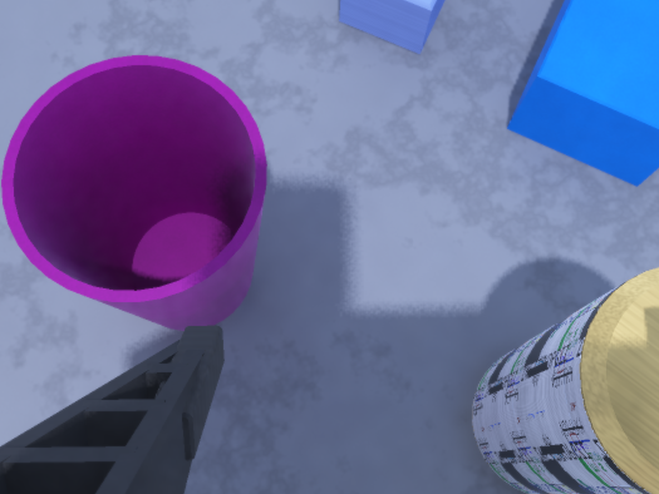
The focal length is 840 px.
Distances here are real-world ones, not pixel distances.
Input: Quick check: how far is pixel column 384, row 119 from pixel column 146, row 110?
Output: Just about 0.117m.
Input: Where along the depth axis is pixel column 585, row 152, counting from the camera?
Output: That's 0.323m.
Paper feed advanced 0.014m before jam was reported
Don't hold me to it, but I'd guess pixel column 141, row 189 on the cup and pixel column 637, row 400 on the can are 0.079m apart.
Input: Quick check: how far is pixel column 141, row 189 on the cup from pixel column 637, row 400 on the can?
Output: Just about 0.181m.
